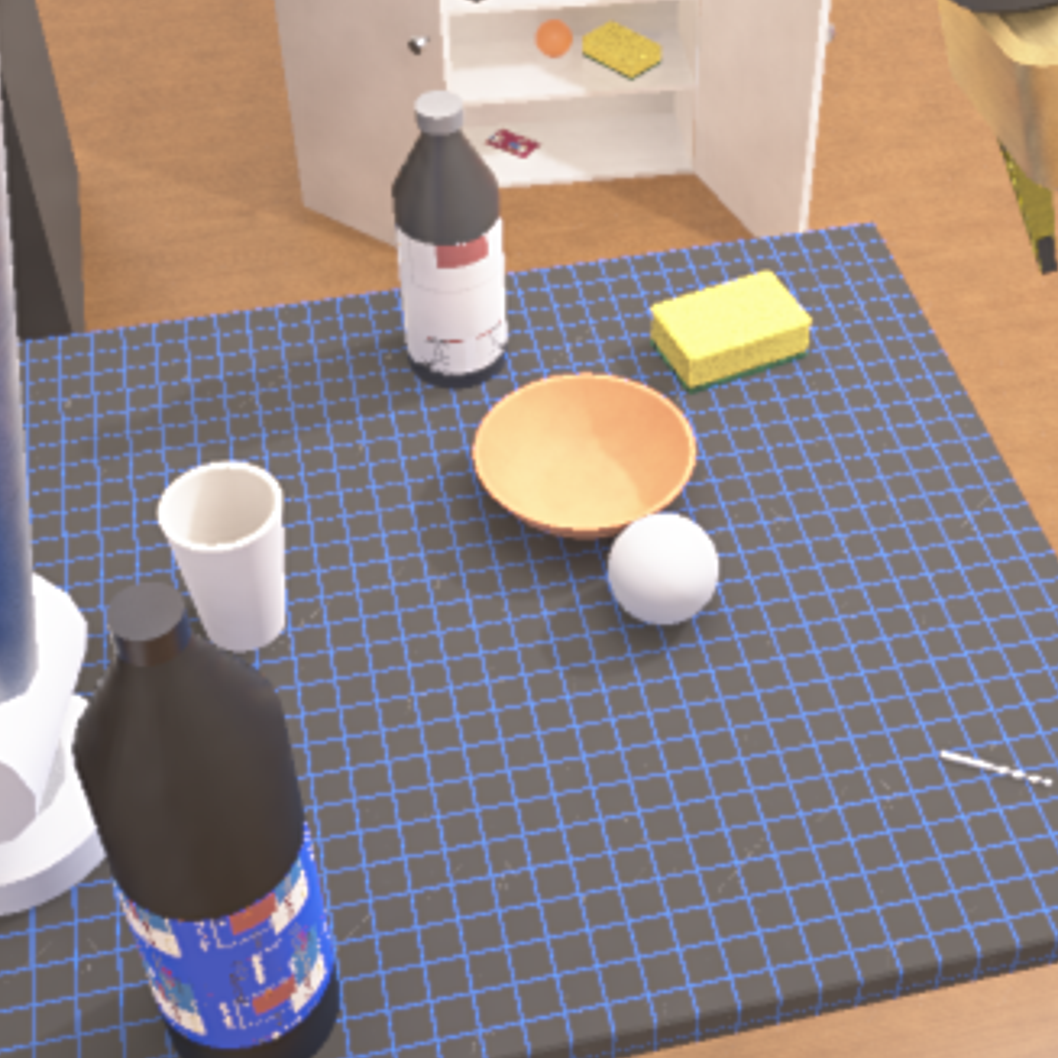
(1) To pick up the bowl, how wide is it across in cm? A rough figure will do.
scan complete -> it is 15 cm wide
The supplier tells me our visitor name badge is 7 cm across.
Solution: 15
